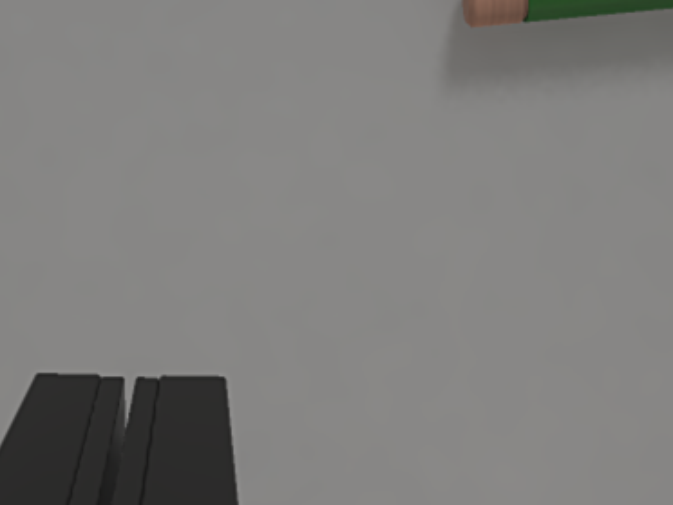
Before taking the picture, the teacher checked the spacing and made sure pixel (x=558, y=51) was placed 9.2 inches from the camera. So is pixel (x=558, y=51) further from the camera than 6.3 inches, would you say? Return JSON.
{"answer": true}
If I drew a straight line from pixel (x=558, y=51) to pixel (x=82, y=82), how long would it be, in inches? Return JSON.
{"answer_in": 4.1}
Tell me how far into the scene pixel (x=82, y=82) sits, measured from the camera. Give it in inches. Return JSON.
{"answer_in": 9.1}
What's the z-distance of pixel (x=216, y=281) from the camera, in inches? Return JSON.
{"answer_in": 9.9}
